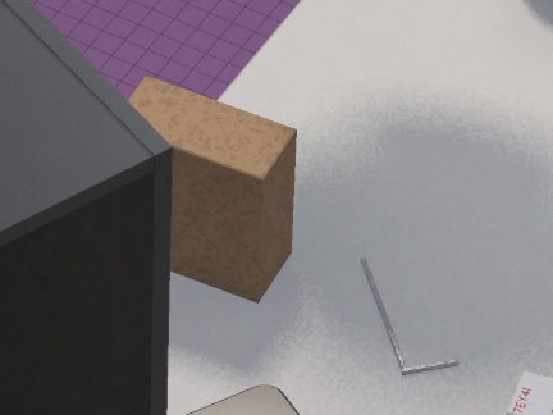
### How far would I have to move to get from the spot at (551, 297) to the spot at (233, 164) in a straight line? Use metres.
0.18

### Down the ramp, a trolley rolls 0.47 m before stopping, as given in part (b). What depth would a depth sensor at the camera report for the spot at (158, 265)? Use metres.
1.84

